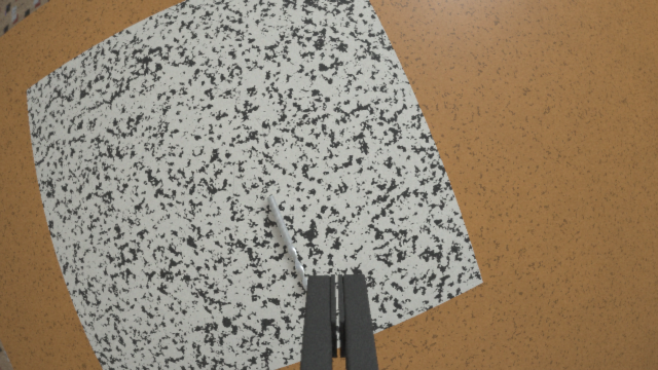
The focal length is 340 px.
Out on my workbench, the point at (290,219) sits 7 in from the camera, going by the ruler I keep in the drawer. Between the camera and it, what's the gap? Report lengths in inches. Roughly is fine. 7
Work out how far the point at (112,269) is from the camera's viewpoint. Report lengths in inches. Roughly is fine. 7
